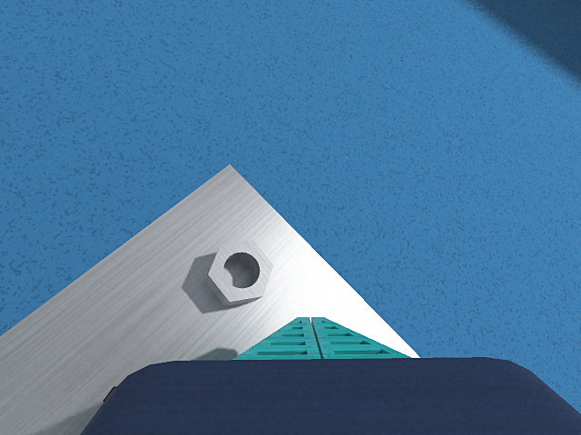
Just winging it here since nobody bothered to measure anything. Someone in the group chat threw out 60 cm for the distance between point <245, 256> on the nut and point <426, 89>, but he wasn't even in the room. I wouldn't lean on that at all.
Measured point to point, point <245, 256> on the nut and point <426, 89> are 19.4 cm apart.
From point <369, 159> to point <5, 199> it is 18.7 cm.
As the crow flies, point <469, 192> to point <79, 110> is 23.7 cm.
